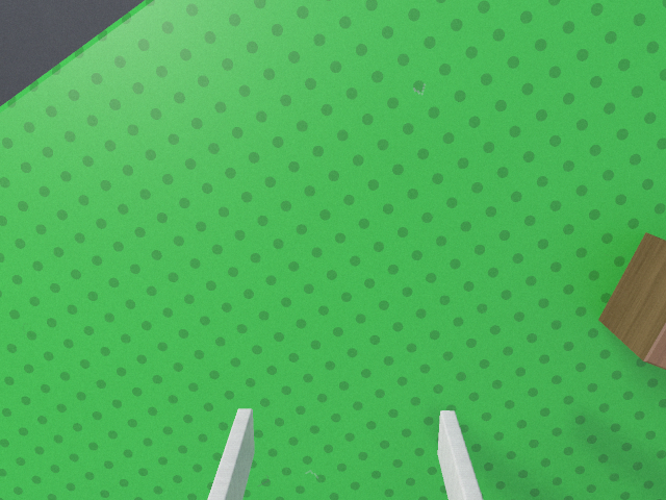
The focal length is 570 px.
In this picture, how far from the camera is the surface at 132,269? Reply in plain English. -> The camera sees the surface at 132,269 at a depth of 179 millimeters.
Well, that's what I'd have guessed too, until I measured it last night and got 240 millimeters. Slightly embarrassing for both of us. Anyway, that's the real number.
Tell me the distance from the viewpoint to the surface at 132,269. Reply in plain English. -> The surface at 132,269 is at a depth of 240 millimeters.
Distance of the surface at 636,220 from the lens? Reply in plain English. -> The surface at 636,220 is at a depth of 226 millimeters.
